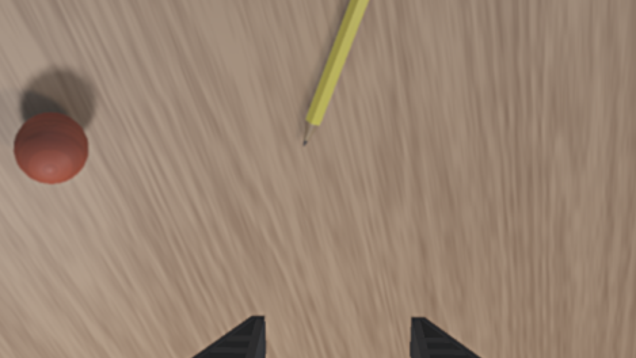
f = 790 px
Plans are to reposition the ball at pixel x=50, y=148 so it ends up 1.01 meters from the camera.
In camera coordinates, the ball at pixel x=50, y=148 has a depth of 0.422 meters.
